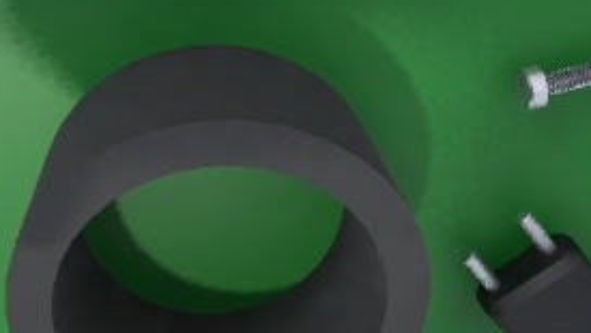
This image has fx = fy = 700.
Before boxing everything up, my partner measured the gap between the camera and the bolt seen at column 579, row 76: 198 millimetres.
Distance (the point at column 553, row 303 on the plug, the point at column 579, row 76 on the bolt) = 72 millimetres.
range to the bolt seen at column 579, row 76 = 198 millimetres.
